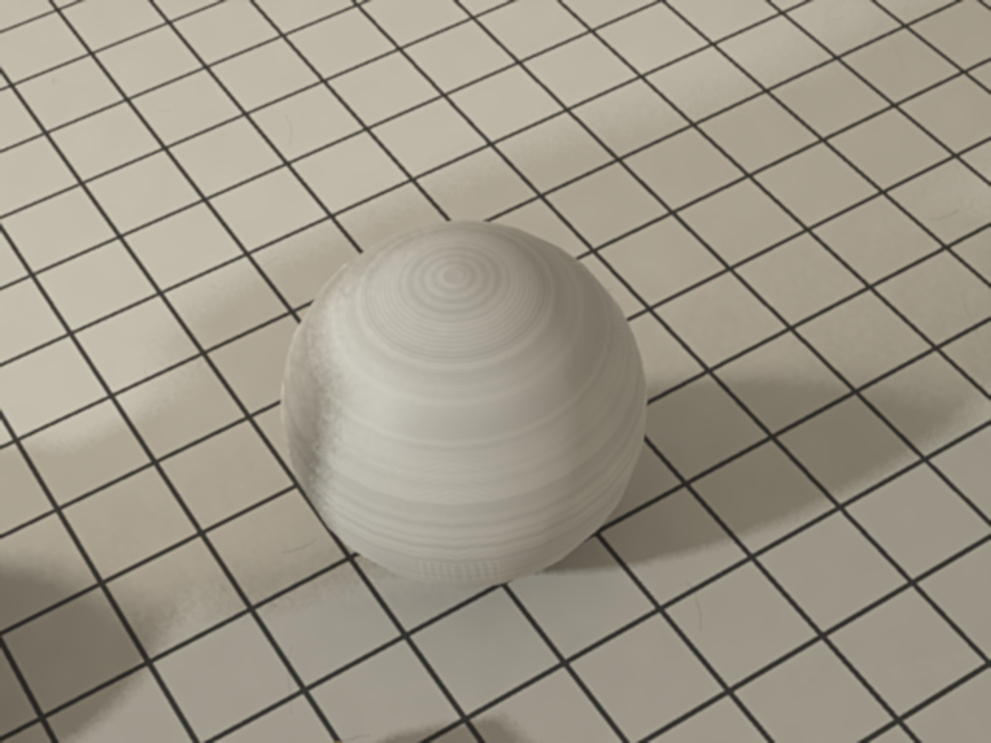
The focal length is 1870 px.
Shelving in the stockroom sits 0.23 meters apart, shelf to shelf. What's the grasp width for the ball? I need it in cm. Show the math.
Distance from the camera ≈ 33.1 cm
Endpoints: (313, 505), (617, 302)
Size in pixels = √((617 - 313)² + (505 - 302)²) = 366 px
Real size = distance from the camera × size in pixels / focal length = 33.1 × 366 / 1870 = 6.5 cm
